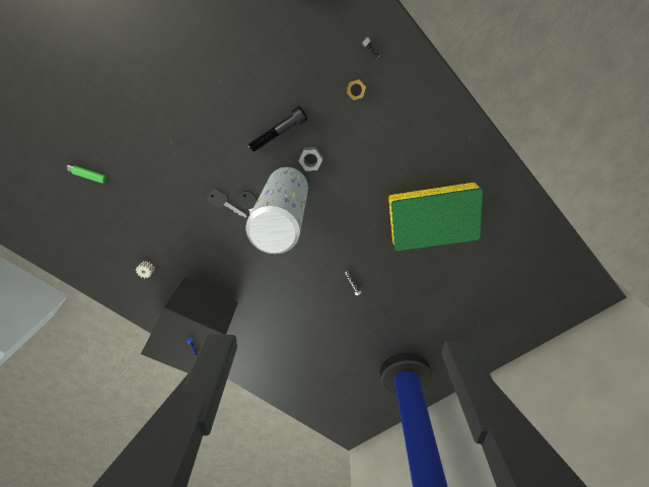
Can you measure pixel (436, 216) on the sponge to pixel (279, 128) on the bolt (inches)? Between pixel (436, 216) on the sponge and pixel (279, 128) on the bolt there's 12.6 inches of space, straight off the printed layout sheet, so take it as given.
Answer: 12.6 inches
